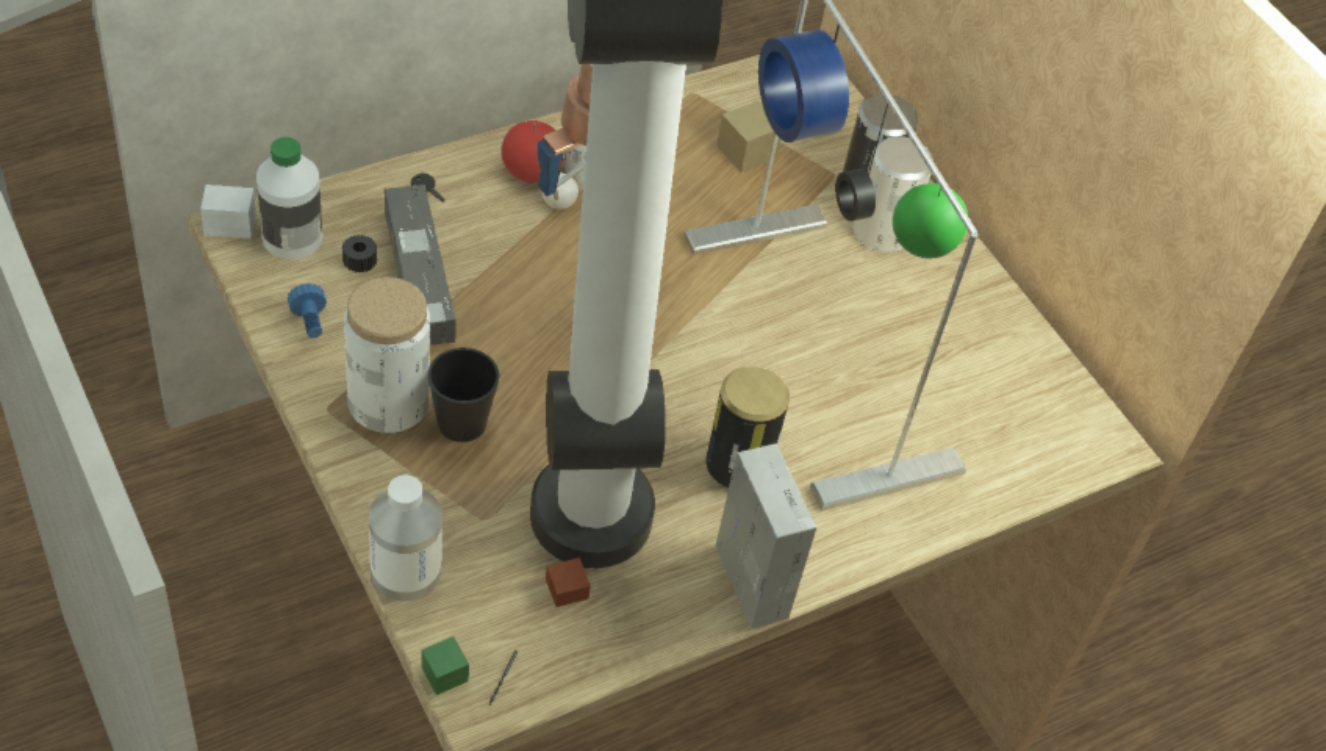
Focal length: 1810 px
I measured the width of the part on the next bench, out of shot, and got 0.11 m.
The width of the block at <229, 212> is 0.06 m.
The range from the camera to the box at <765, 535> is 1.59 m.
